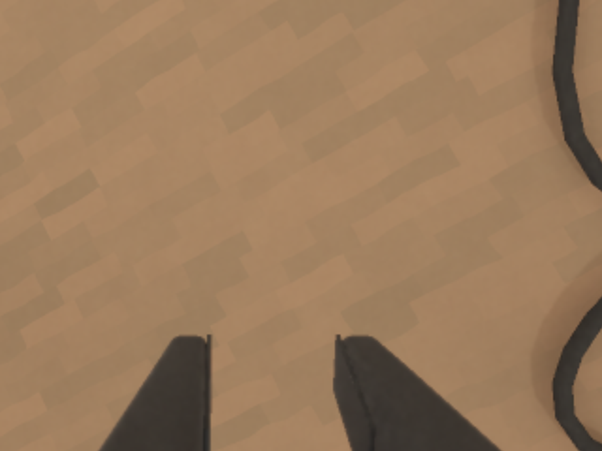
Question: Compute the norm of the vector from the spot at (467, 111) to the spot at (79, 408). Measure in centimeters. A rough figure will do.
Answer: approx. 18 cm

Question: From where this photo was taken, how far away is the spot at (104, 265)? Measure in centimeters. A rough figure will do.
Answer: approx. 24 cm

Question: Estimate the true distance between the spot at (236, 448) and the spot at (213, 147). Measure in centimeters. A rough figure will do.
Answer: approx. 11 cm

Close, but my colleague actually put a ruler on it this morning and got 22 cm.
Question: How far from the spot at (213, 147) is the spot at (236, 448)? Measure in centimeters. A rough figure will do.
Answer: 22 cm

